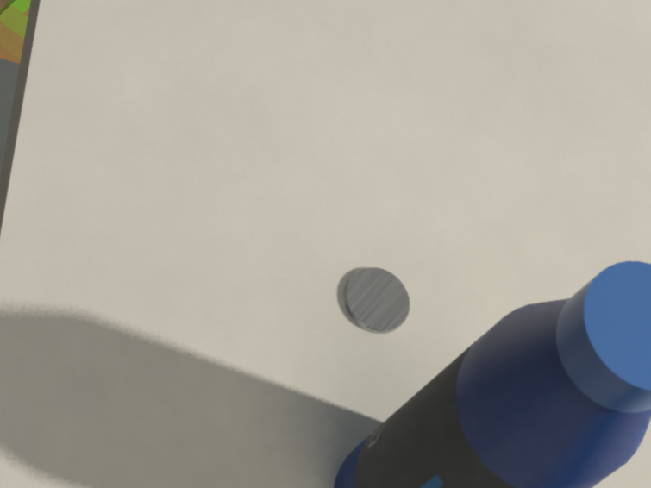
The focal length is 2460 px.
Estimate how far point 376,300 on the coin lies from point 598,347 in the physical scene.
139 mm
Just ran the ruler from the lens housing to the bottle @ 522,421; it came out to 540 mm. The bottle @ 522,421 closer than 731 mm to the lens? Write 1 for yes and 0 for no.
1
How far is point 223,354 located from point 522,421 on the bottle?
Straight line: 111 mm.
